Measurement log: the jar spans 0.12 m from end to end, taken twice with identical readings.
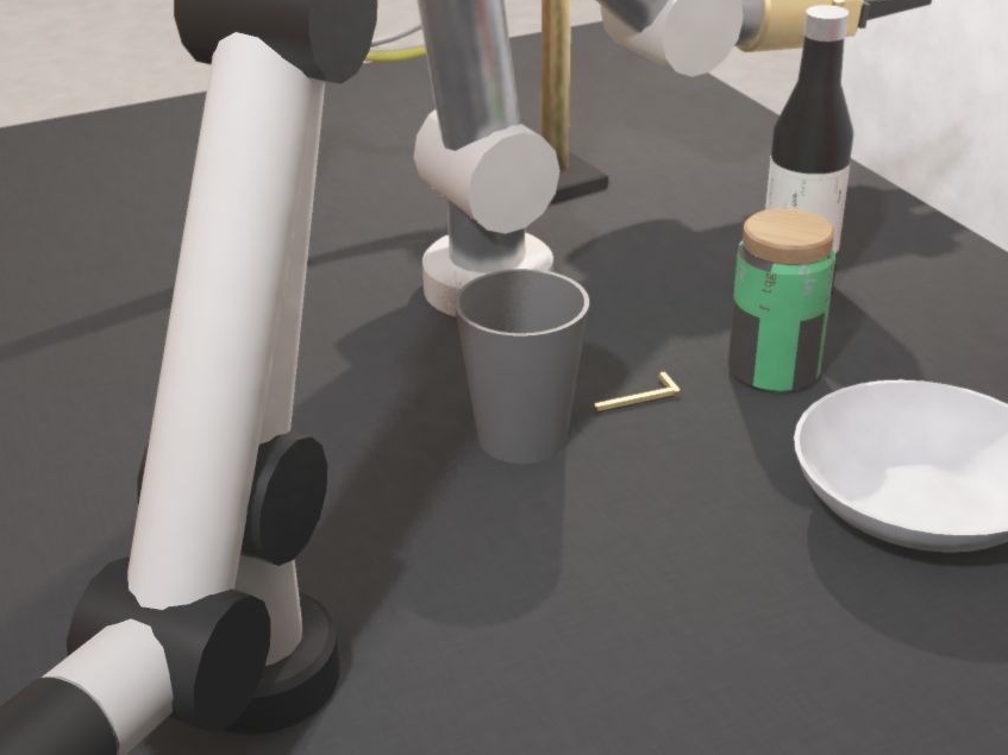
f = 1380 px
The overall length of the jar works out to 0.12 m.
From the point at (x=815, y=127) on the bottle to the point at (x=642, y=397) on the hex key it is 0.223 m.
